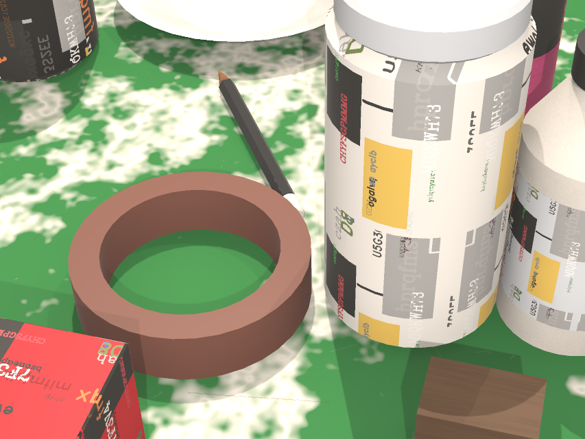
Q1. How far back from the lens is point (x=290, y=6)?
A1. Point (x=290, y=6) is at a depth of 635 mm.

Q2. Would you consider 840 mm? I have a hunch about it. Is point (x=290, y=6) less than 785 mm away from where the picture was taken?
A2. yes

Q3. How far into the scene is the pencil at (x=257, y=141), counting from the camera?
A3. The camera sees the pencil at (x=257, y=141) at a depth of 532 mm.

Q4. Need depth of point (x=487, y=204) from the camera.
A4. Along the camera's viewing axis, point (x=487, y=204) is 393 mm out.

